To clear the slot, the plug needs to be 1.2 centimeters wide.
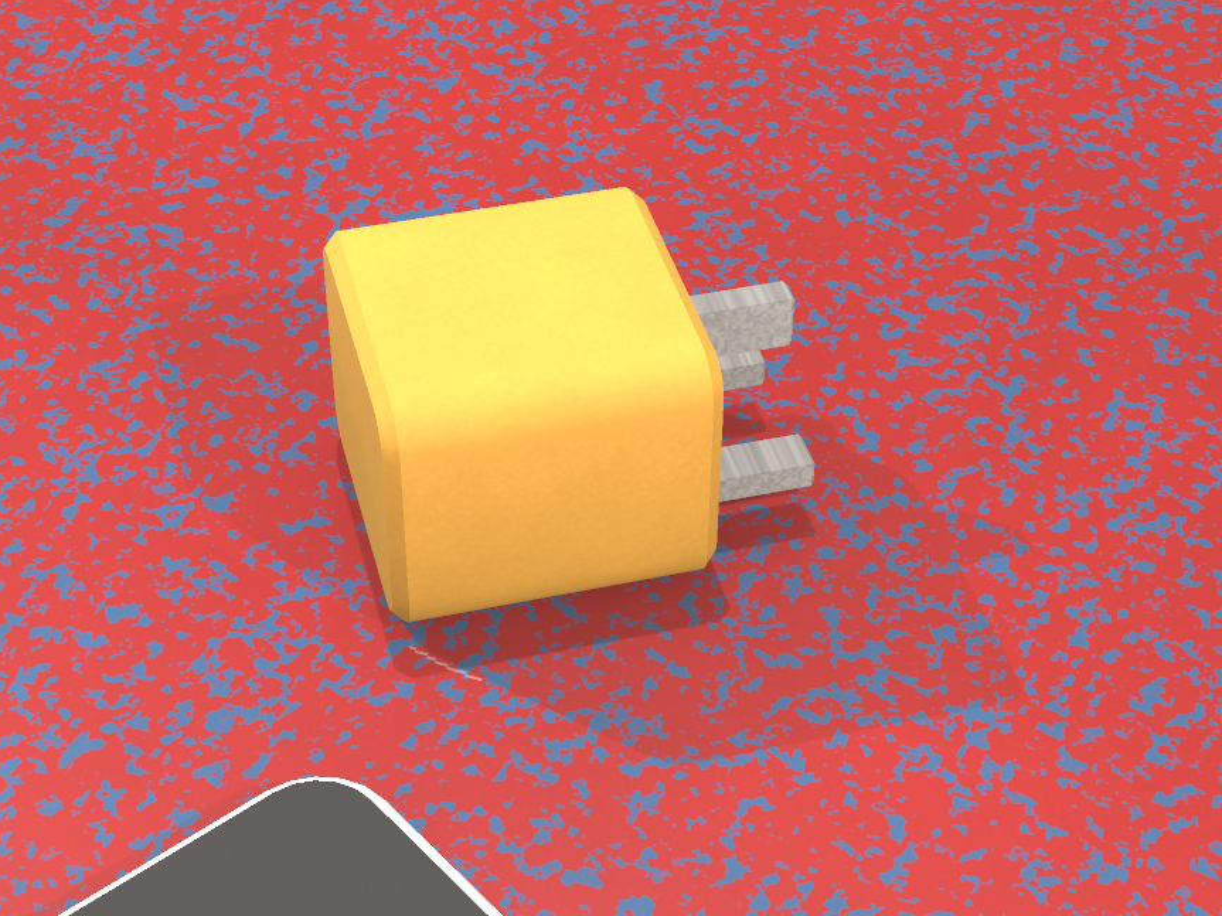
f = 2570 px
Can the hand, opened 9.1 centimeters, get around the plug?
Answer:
Yes.
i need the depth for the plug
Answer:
Measured from the camera, the plug is 31.8 centimeters away.
